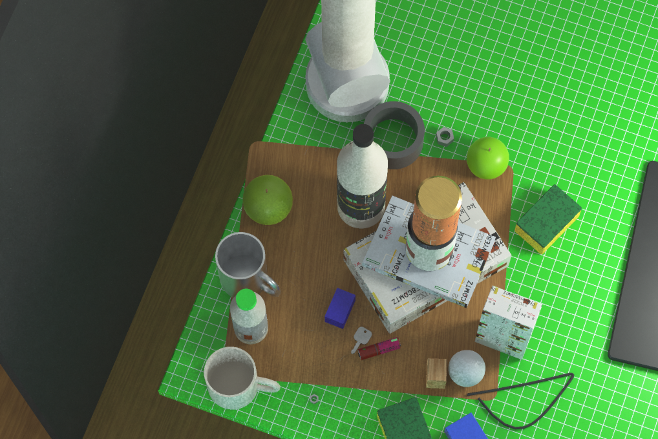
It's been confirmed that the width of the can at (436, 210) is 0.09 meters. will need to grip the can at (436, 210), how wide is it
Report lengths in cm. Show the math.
Actual span ≈ 9.0 cm (as stated)
No estimate is needed, so the answer is 9.0 cm.
